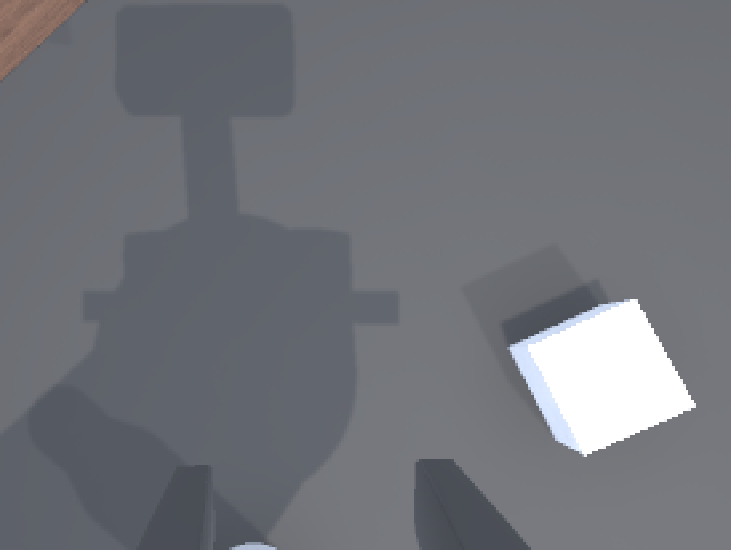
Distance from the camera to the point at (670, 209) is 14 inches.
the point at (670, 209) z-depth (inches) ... 14
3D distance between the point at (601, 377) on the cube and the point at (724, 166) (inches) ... 4.9
